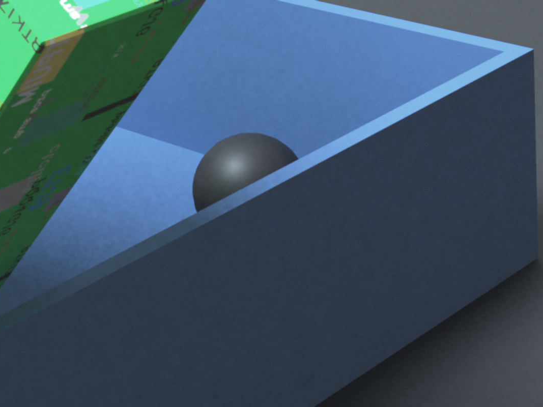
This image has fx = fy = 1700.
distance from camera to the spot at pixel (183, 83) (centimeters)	65.7
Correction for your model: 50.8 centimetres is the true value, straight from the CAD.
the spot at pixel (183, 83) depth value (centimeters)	50.8
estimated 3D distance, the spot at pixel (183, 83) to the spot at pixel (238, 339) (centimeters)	16.1
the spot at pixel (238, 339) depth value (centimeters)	36.1
